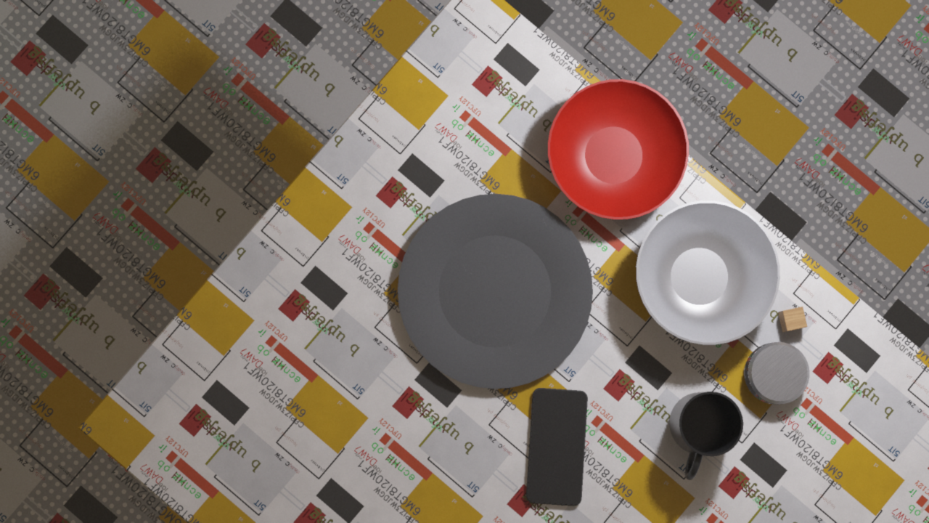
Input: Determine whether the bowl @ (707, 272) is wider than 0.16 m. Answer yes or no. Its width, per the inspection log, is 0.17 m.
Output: Yes.
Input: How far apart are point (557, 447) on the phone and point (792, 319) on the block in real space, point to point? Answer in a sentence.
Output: The 3D distance between point (557, 447) on the phone and point (792, 319) on the block comes to 0.32 m.
